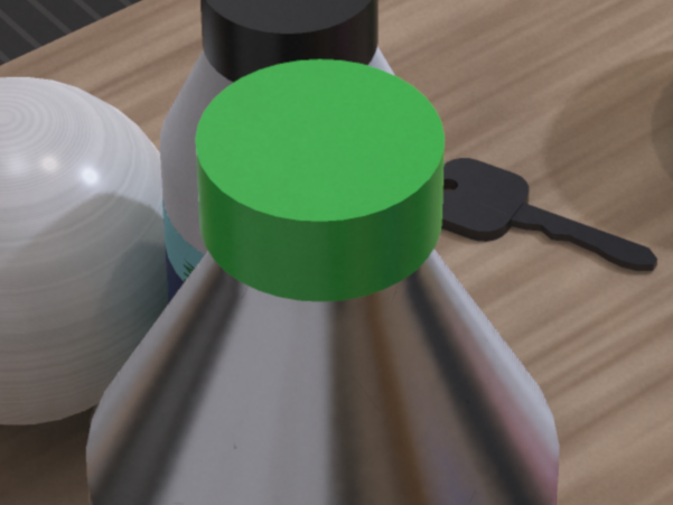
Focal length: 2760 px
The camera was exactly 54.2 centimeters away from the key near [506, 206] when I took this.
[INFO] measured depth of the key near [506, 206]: 54.2 centimeters
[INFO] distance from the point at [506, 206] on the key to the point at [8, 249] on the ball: 12 centimeters
